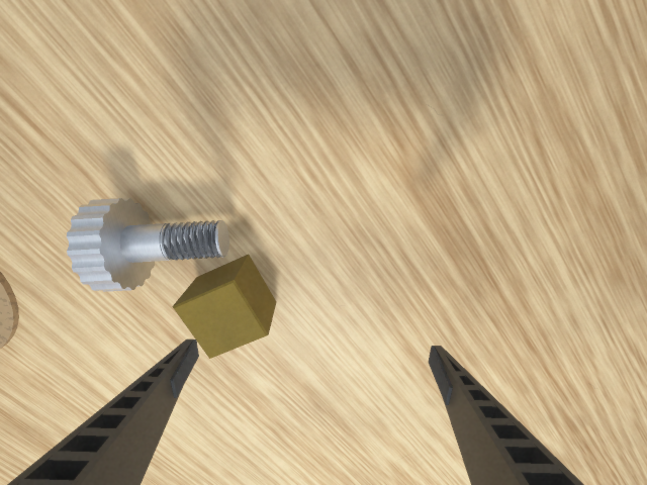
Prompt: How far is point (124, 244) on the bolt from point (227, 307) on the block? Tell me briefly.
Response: They're about 2.3 inches apart.

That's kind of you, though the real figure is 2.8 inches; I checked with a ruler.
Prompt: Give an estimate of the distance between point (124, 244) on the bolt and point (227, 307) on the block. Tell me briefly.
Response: I get 2.8 inches.

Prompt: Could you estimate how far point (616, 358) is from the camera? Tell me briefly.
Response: That's 10.6 inches.

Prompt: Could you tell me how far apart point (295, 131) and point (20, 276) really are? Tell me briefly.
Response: I get 9.2 inches.

